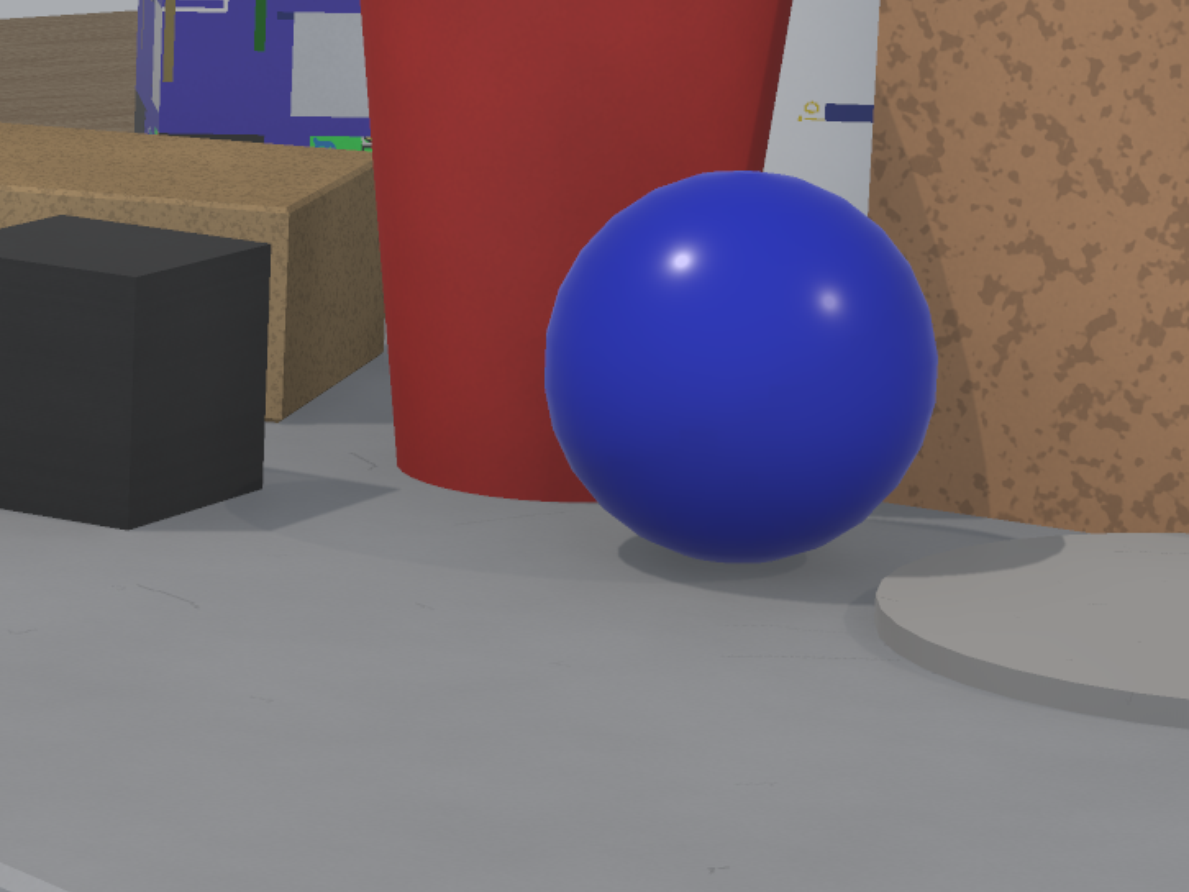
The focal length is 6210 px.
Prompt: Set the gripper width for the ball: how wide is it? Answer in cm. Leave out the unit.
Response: 5.6

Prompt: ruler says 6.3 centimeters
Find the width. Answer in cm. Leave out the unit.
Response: 6.3

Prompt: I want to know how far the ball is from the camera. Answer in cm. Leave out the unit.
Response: 98.3

